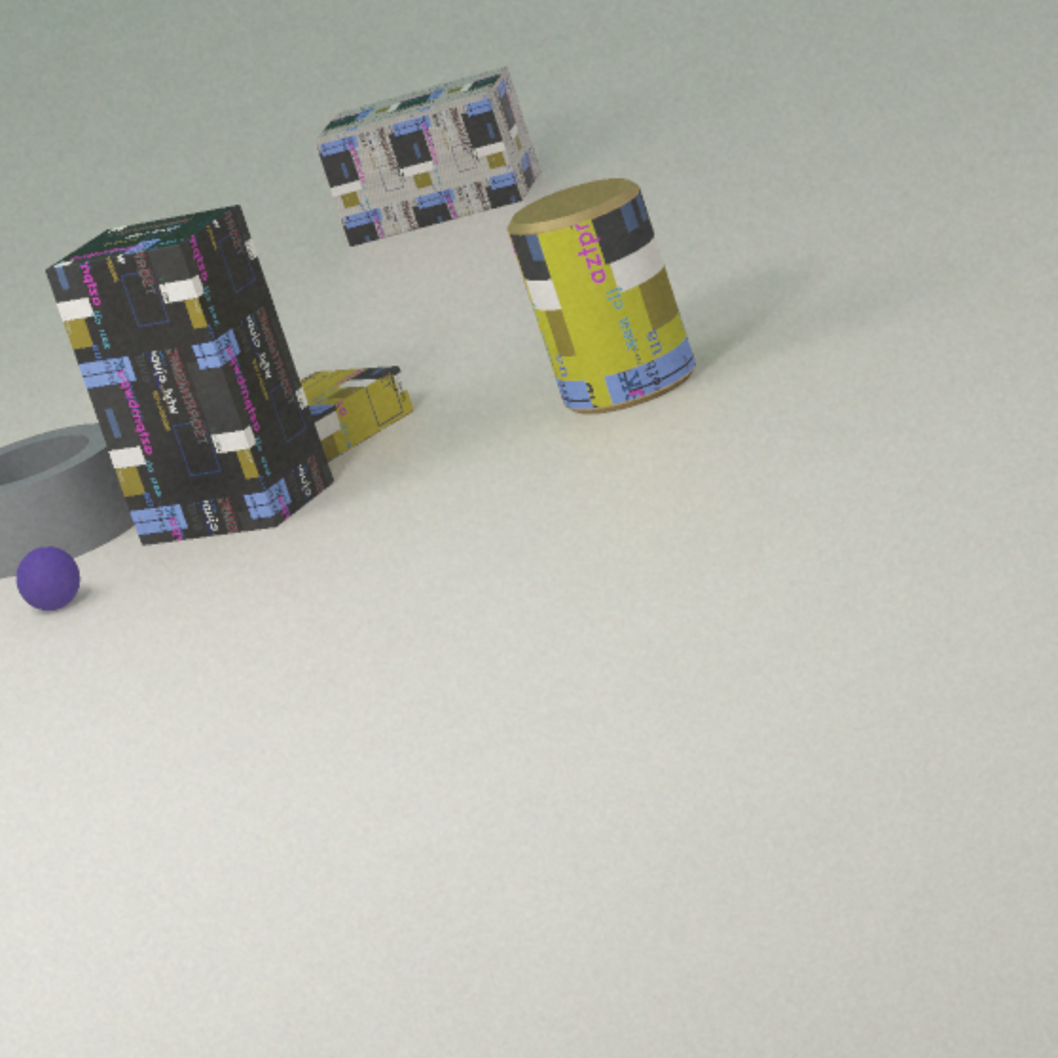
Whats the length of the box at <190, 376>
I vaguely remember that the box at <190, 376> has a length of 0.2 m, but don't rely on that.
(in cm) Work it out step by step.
Depth ≈ 255.3 cm
Edge pixels: (137, 223), (243, 532)
Size in pixels = √((243 − 137)² + (532 − 223)²) = 327 px
Focal length ≈ 4750 px
Real size = depth × size in pixels / focal length = 255.3 × 327 / 4750 = 17.6 cm
